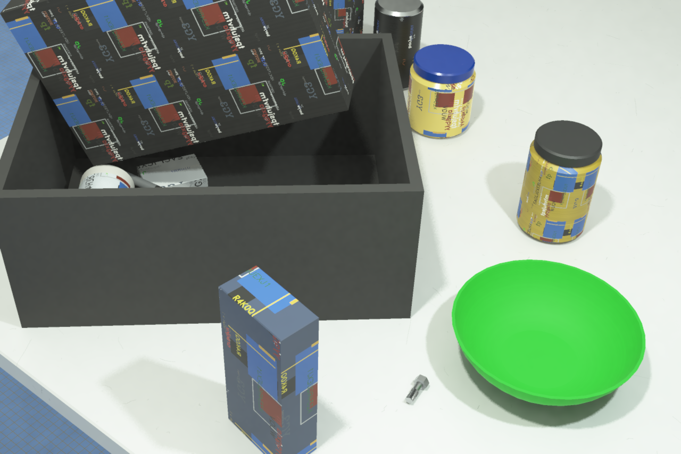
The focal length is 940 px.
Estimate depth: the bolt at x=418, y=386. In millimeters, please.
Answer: It's 908mm away.
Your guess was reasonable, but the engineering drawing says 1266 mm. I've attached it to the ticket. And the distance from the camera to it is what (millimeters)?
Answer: It's 1266mm away.
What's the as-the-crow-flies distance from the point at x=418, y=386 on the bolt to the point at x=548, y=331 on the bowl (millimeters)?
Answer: 225mm
